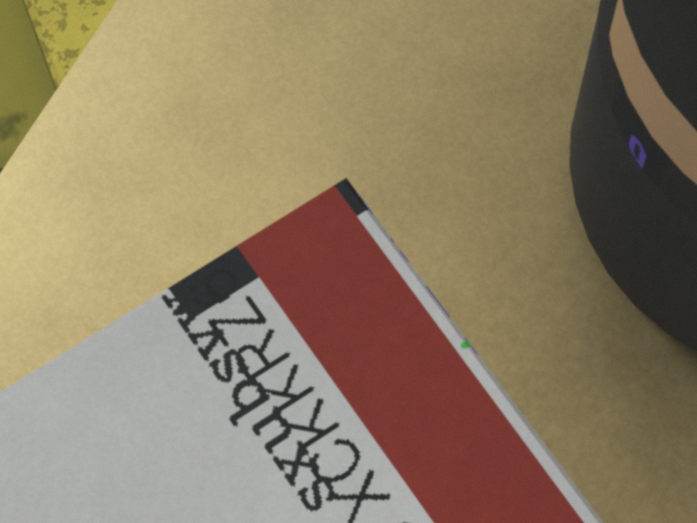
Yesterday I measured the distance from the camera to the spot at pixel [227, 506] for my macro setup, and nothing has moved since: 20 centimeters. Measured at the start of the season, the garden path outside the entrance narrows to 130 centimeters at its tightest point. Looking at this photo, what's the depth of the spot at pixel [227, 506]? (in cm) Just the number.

20

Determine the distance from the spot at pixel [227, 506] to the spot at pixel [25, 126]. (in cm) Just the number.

31.2

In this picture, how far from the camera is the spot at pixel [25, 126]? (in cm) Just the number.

49.8

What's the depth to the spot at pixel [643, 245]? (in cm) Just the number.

21.8

